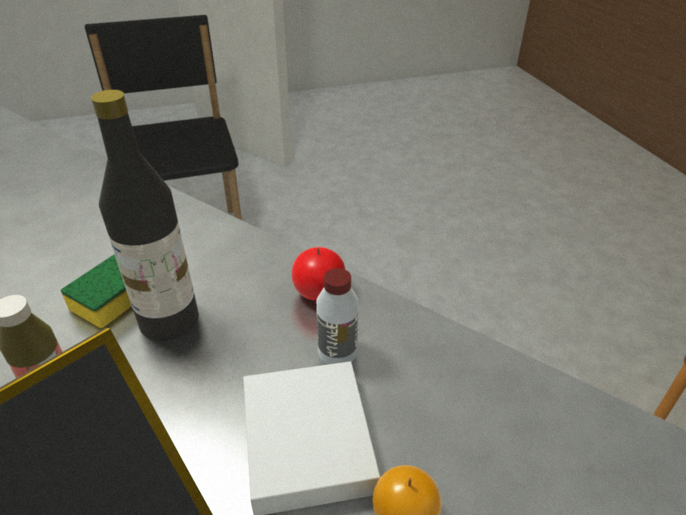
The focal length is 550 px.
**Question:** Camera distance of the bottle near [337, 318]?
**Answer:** Somewhere near 602 millimeters.

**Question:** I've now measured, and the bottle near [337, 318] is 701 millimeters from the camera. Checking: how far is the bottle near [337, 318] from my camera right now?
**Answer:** That's given as 701 millimeters.

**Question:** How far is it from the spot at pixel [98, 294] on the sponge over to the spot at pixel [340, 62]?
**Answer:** Straight line: 3711 millimeters.

